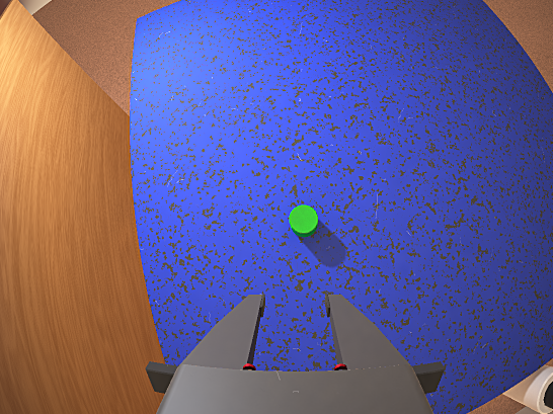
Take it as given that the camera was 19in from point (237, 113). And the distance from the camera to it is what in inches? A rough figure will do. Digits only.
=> 19
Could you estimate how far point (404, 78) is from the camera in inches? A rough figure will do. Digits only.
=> 18
